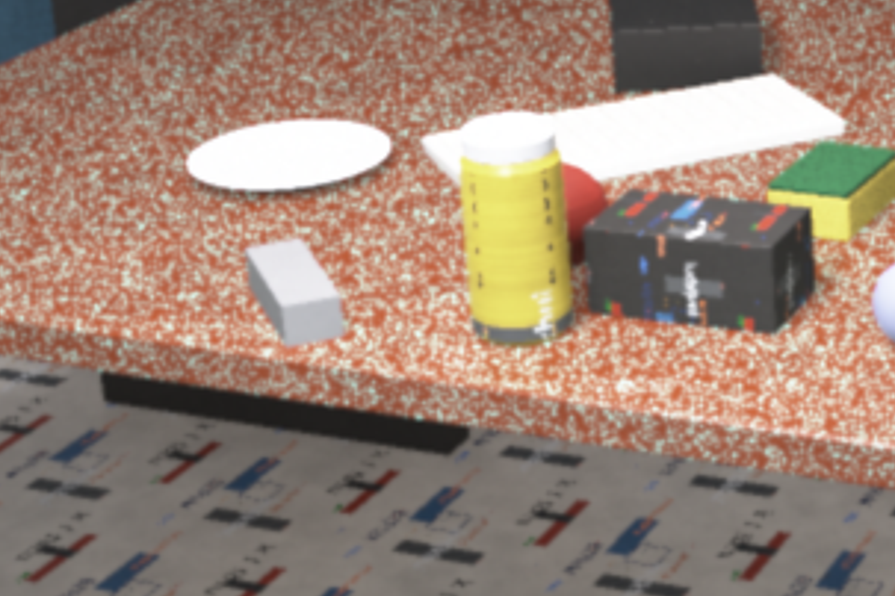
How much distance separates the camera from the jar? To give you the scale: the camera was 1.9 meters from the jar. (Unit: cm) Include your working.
Distance from the camera = 190.0 cm (your figure)
There's nothing to calculate: the depth is 190.0 cm.
